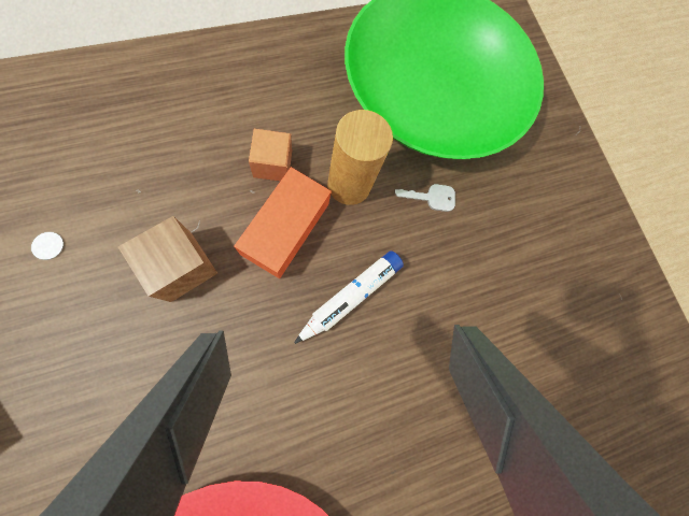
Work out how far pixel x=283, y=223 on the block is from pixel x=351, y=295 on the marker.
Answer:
About 0.078 m.
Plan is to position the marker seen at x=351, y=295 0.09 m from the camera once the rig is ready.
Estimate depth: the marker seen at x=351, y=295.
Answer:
About 0.274 m.
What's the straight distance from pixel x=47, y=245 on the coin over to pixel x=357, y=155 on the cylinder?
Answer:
About 0.253 m.
